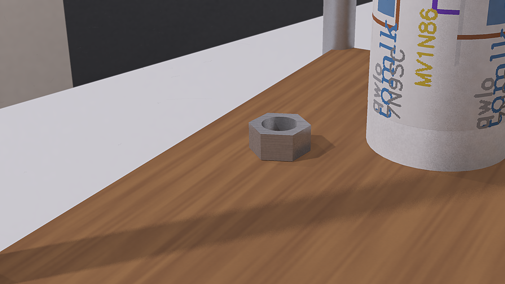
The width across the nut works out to 2.2 centimetres.
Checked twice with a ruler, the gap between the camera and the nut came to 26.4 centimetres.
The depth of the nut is 26.4 centimetres.
